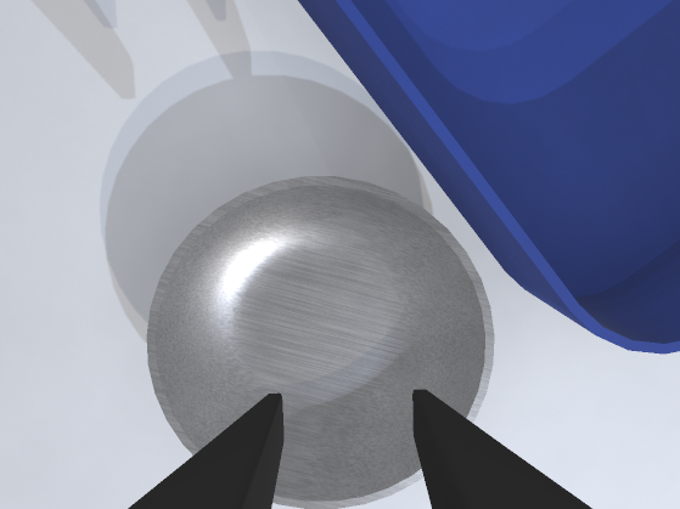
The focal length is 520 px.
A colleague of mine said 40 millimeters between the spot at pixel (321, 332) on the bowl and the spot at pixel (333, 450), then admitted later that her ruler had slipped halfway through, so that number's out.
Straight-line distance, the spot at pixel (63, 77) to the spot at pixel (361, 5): 110 millimeters.
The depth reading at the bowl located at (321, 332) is 199 millimeters.
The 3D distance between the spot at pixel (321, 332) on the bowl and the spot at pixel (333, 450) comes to 44 millimeters.
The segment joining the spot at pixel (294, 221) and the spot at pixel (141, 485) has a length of 126 millimeters.
